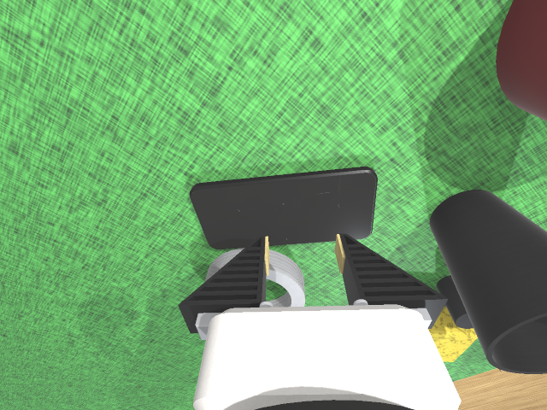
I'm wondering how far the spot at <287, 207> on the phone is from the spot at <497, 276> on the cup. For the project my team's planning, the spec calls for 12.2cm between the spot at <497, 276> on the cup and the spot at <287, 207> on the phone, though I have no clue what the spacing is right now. 13.9cm
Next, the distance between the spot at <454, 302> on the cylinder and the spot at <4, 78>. 39.3cm
